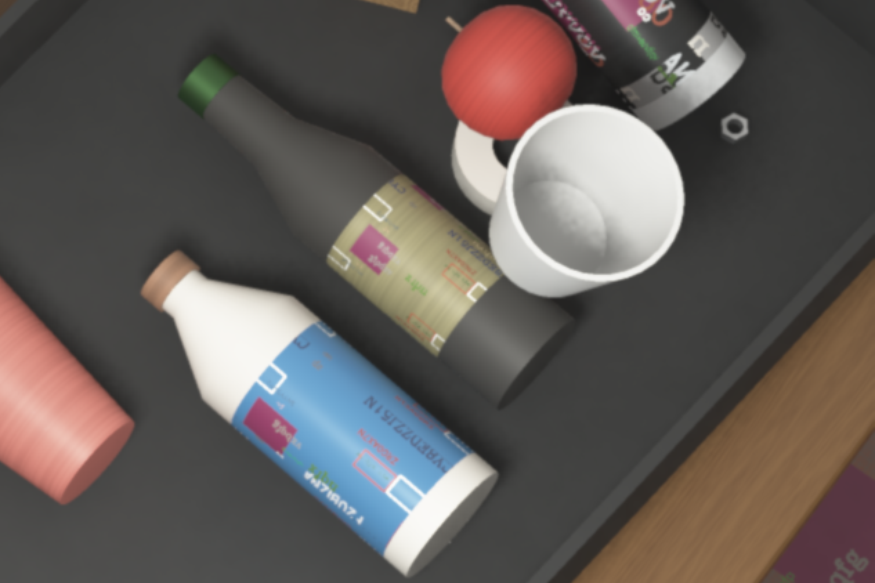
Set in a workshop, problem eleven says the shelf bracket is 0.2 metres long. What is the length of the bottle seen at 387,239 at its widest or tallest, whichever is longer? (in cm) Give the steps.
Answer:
Depth ≈ 283.1 cm
Edges: (193, 72), (541, 369)
Size in pixels = √((541 - 193)² + (369 - 72)²) = 458 px
Focal length ≈ 5580 px
Real size = depth × size in pixels / focal length = 283.1 × 458 / 5580 = 23.2 cm
